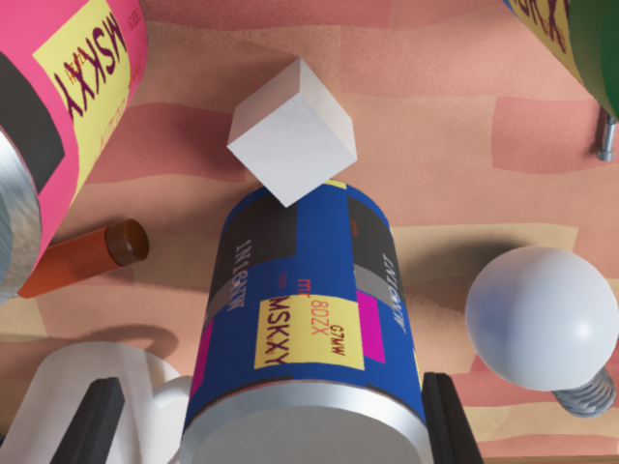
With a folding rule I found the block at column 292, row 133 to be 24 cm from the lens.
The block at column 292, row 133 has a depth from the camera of 24 cm.
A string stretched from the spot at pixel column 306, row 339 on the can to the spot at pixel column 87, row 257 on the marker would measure 14.9 cm.
